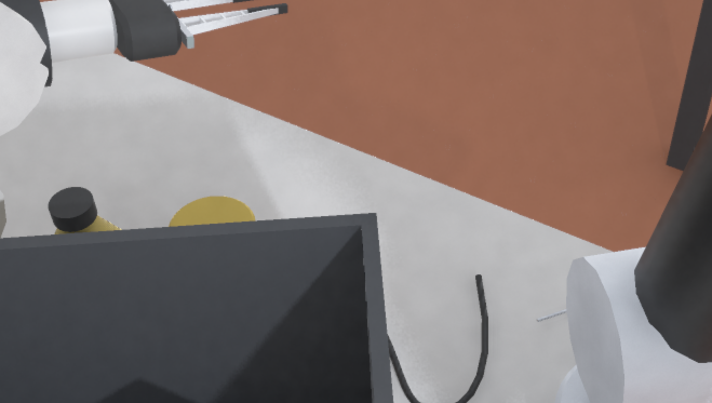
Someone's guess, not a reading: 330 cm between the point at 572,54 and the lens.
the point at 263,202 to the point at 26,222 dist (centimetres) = 22
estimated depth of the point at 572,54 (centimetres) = 259
